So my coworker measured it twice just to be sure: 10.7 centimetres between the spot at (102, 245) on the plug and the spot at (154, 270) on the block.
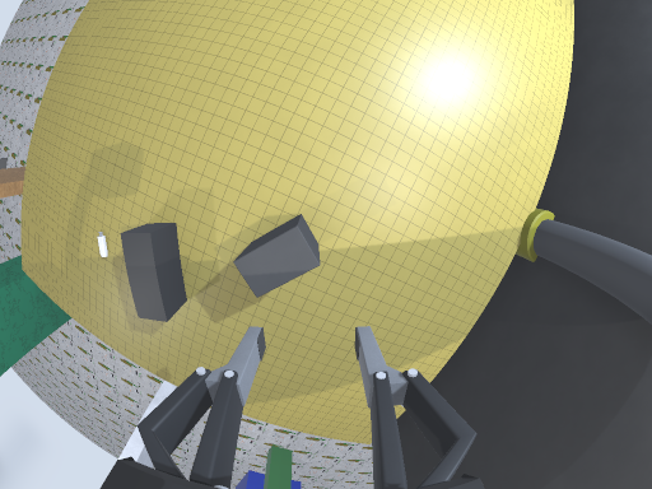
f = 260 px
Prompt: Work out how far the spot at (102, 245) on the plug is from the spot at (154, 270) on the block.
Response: 10.7 centimetres

